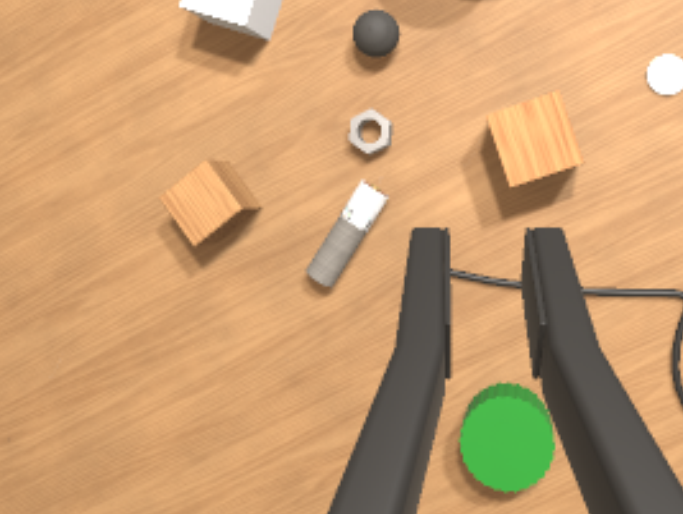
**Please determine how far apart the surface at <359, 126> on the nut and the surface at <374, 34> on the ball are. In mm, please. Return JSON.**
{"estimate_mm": 61}

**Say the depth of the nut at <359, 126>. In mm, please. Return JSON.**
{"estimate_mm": 470}

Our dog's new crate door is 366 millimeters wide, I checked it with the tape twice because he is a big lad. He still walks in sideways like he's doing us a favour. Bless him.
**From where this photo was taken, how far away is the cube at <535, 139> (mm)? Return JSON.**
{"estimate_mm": 410}

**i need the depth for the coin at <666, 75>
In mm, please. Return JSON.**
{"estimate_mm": 428}

